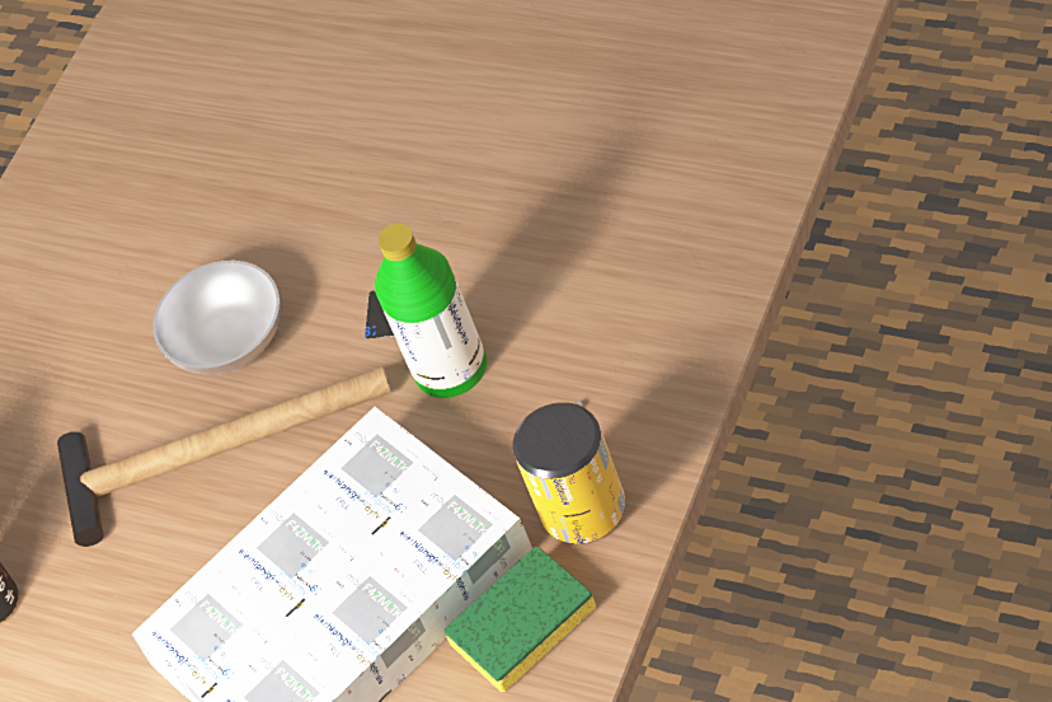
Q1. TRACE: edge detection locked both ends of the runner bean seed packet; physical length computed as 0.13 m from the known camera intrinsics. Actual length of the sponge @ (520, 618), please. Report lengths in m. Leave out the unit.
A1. 0.11

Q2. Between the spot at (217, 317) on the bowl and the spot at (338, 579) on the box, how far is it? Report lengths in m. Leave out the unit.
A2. 0.37

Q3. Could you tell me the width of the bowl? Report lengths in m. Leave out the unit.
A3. 0.12

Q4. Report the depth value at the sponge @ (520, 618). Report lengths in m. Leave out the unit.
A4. 2.26

